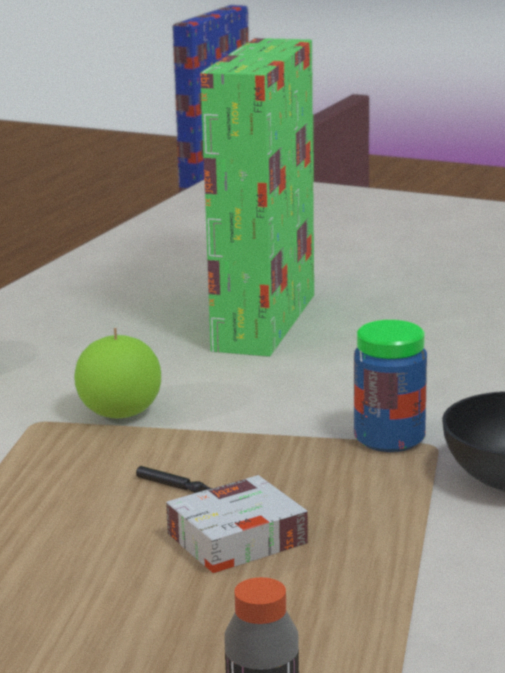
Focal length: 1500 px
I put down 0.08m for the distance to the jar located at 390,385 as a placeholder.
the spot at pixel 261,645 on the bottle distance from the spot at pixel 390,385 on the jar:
0.407m.
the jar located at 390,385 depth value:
1.227m.
